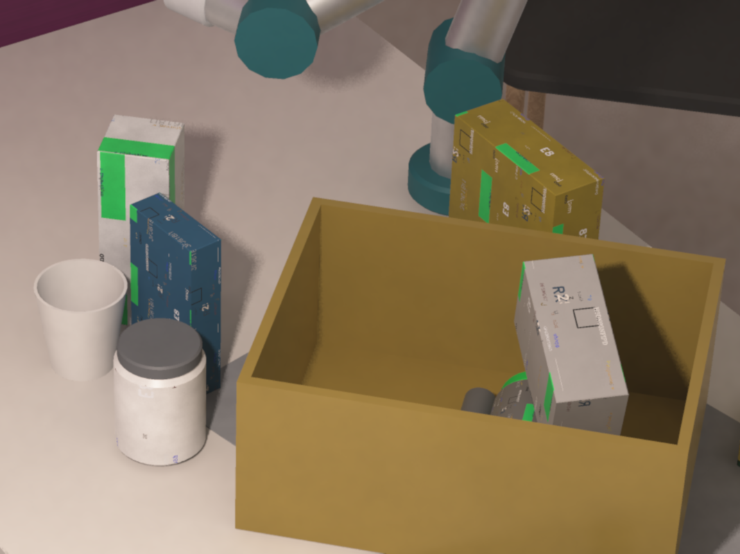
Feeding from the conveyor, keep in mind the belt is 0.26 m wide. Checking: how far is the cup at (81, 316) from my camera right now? 2.73 m, roughly.
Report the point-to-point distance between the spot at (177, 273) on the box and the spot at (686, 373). About 0.5 m apart.
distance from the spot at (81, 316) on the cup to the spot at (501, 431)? 0.47 m
